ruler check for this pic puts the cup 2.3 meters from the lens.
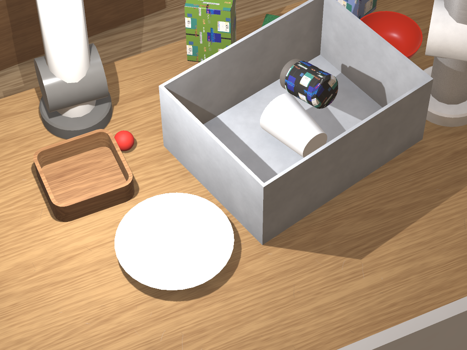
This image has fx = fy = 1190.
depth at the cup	2.3 meters
